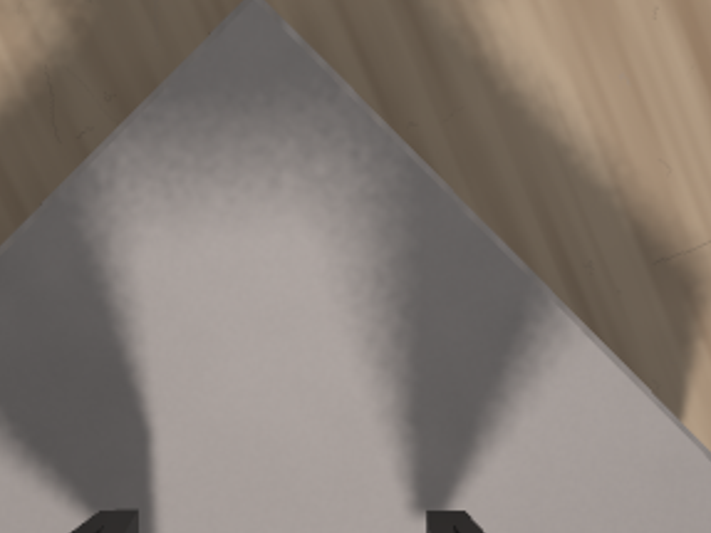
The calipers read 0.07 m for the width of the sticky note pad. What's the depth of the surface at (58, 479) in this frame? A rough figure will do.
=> about 0.1 m
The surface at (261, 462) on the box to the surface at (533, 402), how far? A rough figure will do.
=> about 0.03 m
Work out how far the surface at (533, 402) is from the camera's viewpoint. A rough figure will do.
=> about 0.11 m
